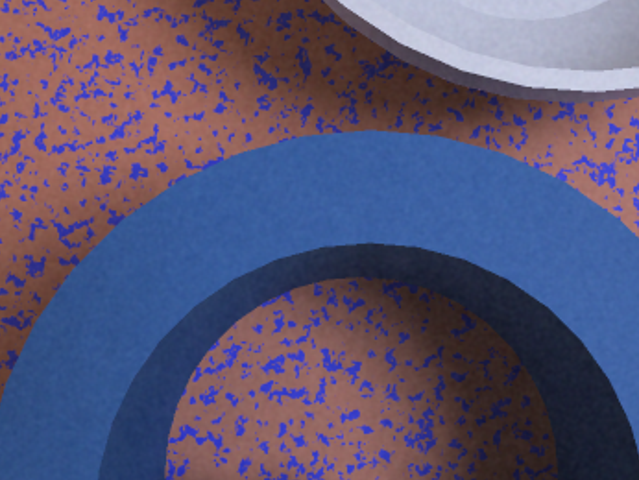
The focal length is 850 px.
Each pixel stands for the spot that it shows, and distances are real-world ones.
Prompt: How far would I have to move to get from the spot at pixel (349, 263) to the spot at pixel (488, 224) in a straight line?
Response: 3 centimeters

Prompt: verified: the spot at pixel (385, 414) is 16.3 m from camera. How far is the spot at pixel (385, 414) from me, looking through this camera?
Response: I think there's been a mix-up: it looks like 16.3 centimeters, not 16.3 m.

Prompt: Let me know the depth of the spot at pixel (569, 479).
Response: 15.2 centimeters

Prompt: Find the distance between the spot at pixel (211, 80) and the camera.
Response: 17.3 centimeters

